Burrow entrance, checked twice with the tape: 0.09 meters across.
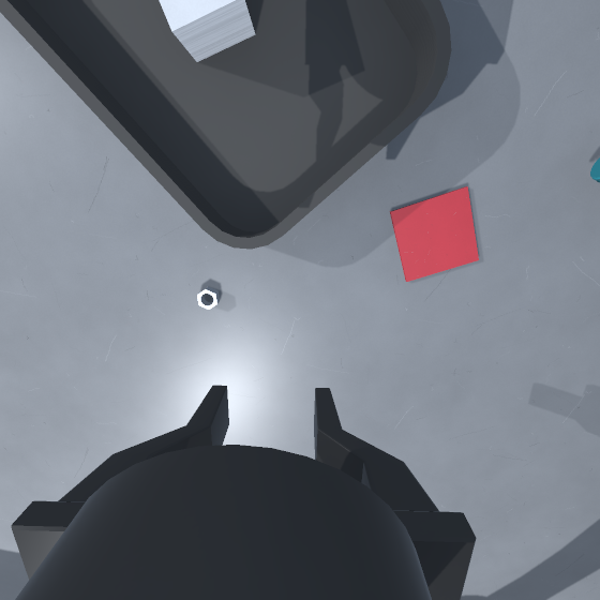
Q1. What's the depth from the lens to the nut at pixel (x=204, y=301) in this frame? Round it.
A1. 0.22 meters

